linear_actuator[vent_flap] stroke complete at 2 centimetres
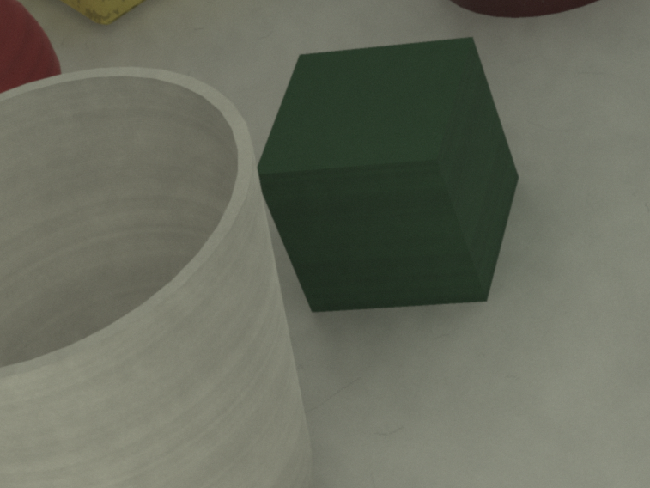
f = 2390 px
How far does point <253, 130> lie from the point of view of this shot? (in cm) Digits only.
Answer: 60.9
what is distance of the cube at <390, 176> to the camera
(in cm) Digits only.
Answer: 51.3
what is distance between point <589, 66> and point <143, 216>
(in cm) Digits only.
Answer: 13.3
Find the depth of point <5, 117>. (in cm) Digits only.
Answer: 50
